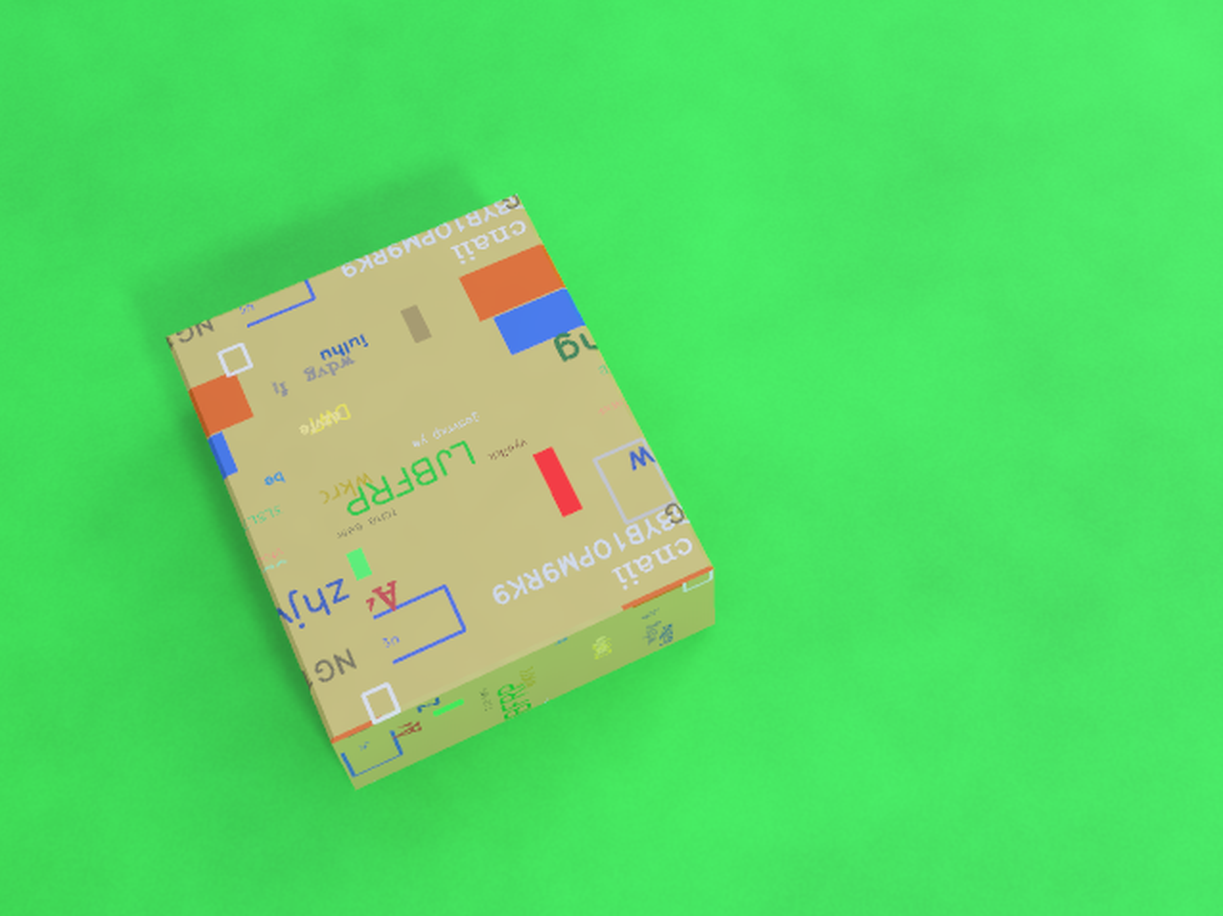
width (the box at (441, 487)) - 7 centimeters
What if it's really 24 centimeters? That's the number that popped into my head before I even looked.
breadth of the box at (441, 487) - 7 centimeters
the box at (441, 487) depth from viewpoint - 37 centimeters
